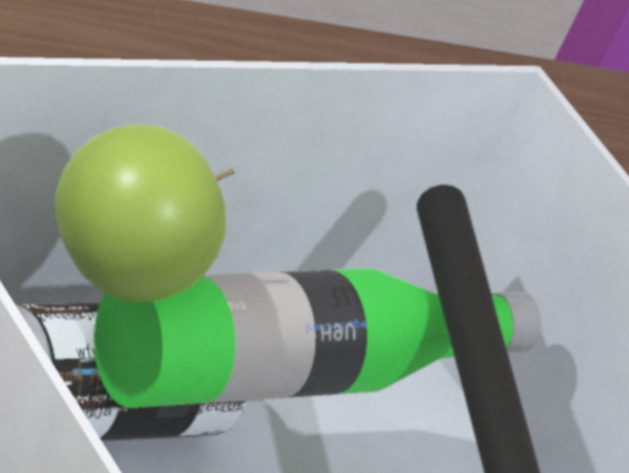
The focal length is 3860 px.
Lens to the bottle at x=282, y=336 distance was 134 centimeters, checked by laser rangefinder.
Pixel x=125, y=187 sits 128 centimeters from the camera.
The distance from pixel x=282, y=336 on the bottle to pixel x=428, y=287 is 19 centimeters.
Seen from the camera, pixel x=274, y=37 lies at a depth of 167 centimeters.
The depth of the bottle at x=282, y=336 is 134 centimeters.
